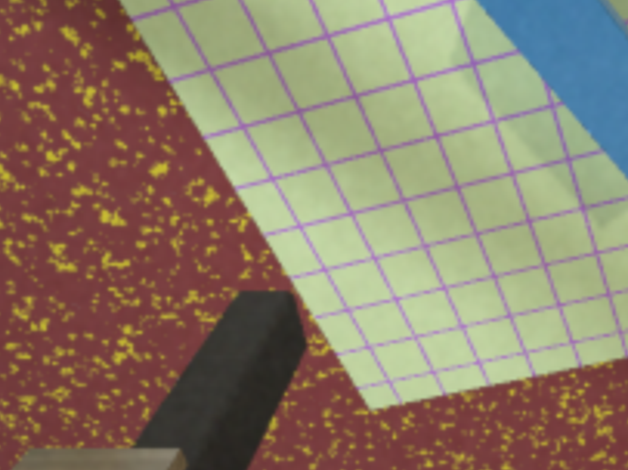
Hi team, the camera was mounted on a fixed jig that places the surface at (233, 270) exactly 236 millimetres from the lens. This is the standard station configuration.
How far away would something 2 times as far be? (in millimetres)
472 millimetres.
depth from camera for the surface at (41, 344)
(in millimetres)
274 millimetres.
